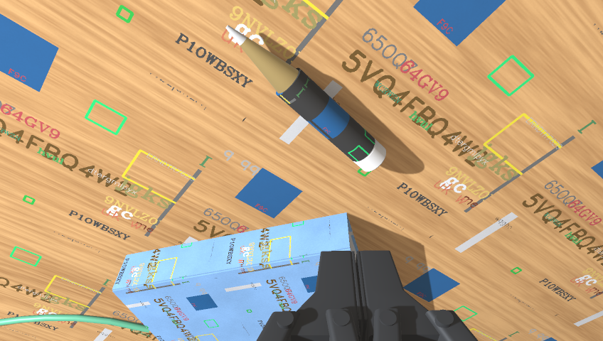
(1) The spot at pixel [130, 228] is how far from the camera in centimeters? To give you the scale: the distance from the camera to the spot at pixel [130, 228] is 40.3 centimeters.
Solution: The answer is 40.3 centimeters.
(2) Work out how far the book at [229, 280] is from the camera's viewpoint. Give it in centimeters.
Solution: The depth is 38.3 centimeters.
